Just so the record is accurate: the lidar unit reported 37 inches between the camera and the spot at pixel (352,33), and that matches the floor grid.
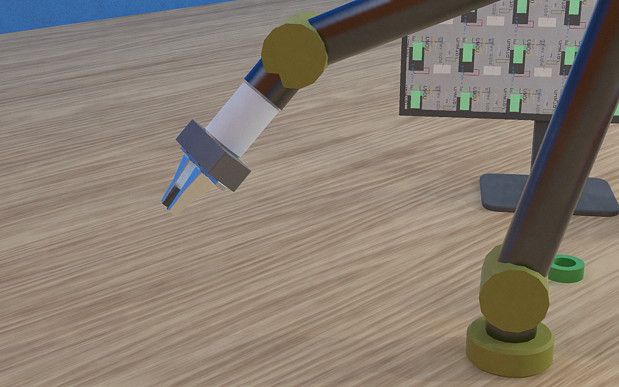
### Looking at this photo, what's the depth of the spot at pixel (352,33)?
37 inches

